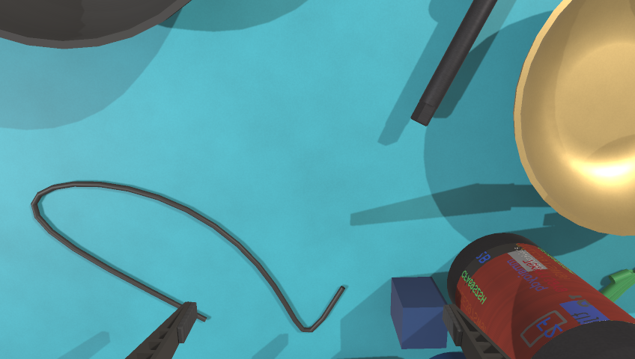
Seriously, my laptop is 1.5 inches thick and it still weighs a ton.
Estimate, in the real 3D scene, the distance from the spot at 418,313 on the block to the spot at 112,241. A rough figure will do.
7 inches.
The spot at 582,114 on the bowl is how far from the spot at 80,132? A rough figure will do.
11 inches.
